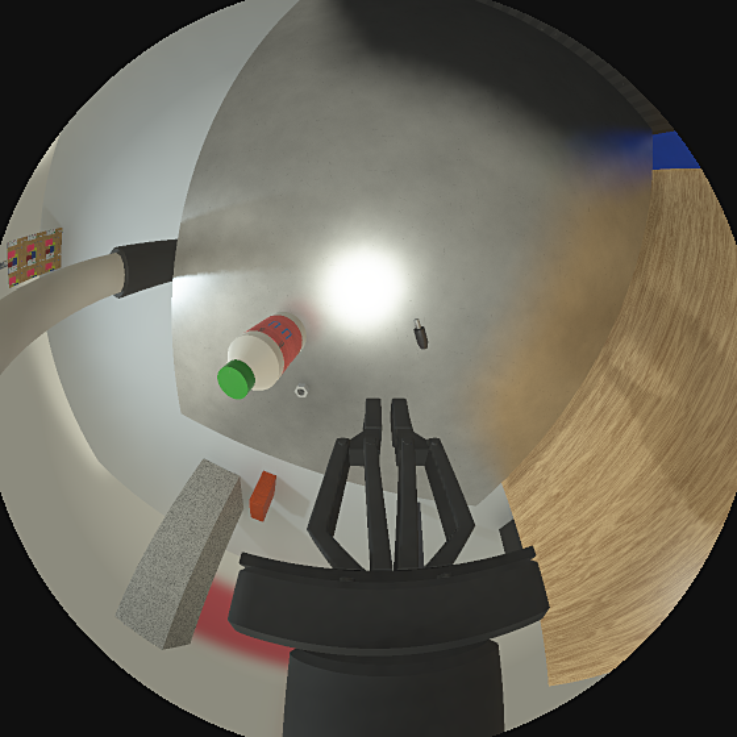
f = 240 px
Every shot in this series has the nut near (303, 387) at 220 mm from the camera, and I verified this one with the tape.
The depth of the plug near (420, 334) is 186 mm.
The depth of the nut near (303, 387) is 220 mm.
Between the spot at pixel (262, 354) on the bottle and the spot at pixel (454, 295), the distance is 148 mm.
